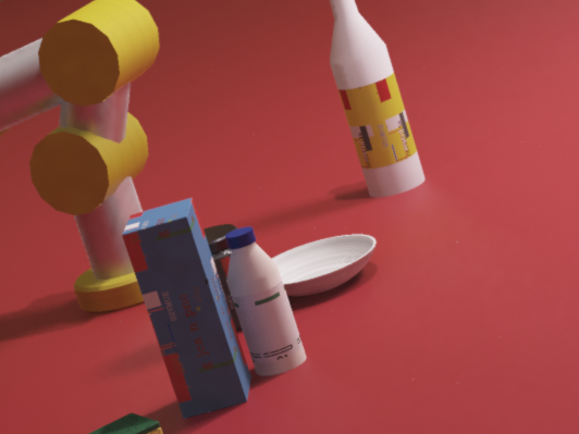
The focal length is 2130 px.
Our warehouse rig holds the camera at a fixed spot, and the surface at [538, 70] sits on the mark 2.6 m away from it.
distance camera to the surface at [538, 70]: 2.6 m
